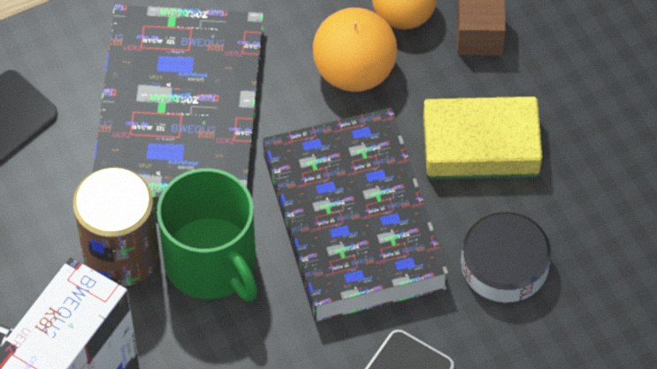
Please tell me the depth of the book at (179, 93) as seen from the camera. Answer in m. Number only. 2.38
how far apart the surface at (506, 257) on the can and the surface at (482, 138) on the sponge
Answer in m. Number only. 0.13
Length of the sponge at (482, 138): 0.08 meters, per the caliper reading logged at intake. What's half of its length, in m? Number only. 0.04
